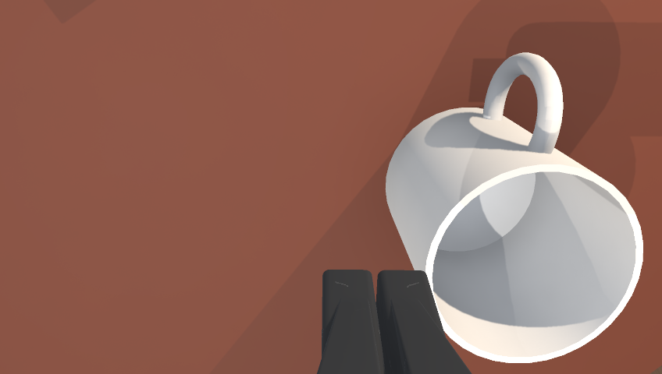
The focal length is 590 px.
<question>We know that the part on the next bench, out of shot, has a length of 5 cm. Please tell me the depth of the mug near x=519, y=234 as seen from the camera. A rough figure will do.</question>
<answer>approx. 34 cm</answer>
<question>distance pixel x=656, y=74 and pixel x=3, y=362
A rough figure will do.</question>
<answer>approx. 43 cm</answer>
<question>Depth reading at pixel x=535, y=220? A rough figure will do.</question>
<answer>approx. 33 cm</answer>
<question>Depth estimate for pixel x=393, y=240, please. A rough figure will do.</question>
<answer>approx. 35 cm</answer>
